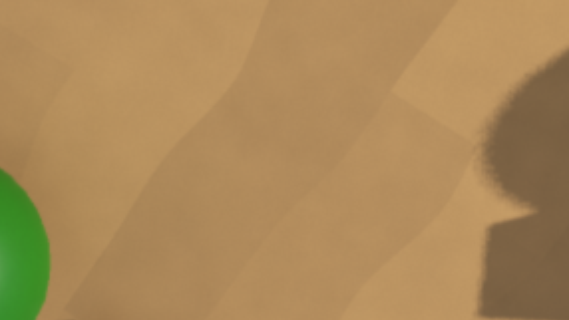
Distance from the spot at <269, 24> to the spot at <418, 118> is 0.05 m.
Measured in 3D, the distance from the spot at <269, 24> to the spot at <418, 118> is 0.05 m.
